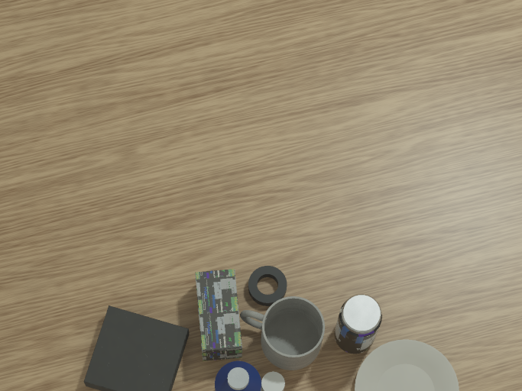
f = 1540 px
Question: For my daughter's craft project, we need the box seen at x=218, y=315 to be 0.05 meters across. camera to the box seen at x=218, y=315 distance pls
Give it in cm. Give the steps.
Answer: True size ≈ 5.8 cm
Endpoints: (198, 316), (238, 313)
Size in pixels = √((238 − 198)² + (316 − 313)²) = 40 px
Depth = focal length × true size / size in pixels = 1540 × 5.8 / 40 = 223.3 cm
